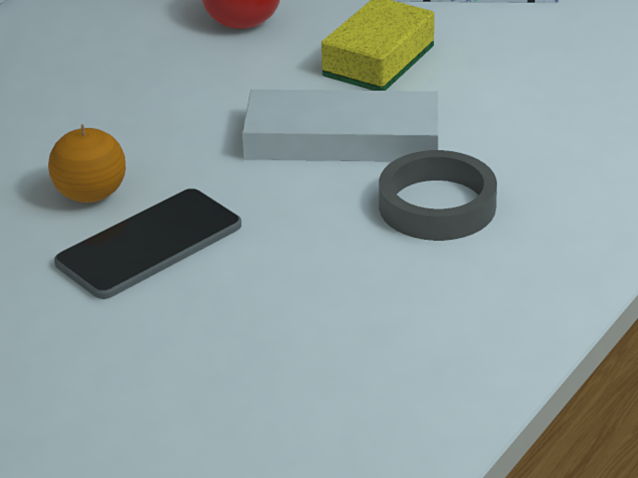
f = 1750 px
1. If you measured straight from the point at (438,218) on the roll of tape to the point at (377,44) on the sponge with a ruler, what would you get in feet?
0.8
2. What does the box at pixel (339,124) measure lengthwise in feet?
0.5
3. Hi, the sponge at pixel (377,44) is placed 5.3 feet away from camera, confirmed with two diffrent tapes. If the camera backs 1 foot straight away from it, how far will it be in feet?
6.3
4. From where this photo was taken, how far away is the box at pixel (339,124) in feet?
5
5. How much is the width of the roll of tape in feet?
0.3
